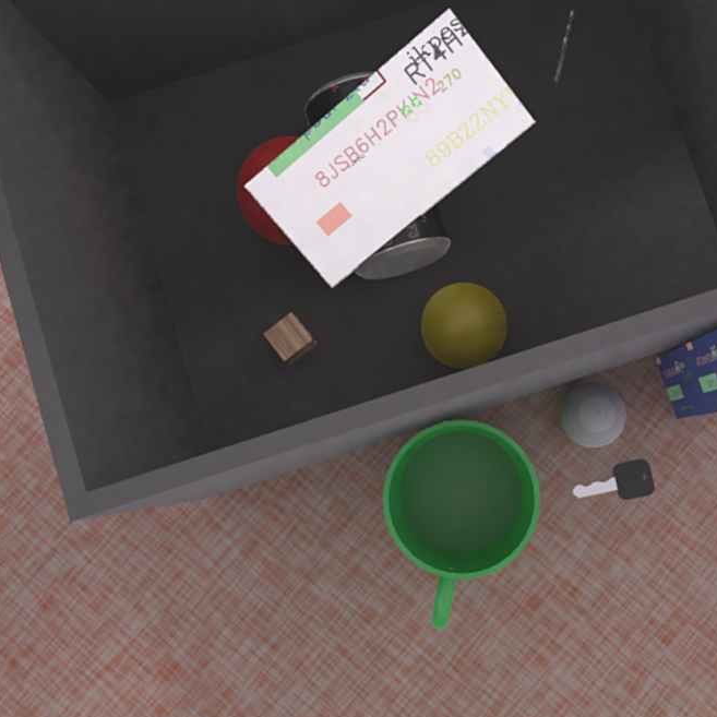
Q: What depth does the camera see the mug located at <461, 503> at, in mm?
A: Approximately 598 mm.
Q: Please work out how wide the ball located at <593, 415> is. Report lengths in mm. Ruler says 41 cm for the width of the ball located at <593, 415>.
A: I think there's been a mix-up: it looks like 41 mm, not 41 cm.
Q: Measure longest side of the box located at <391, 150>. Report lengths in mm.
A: 132 mm.
